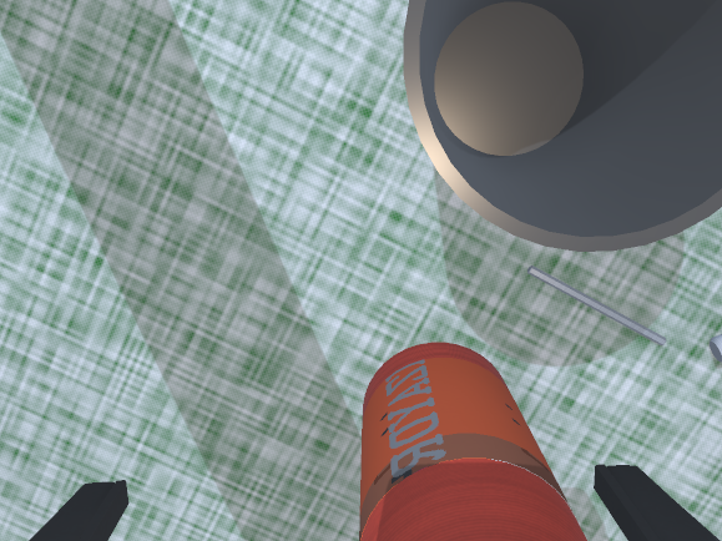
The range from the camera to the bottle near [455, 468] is 0.14 m.
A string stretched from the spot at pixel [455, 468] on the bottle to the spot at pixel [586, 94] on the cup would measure 0.12 m.
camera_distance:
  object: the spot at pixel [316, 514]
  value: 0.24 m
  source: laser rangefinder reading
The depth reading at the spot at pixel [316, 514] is 0.24 m.
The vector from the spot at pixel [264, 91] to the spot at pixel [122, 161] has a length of 0.05 m.
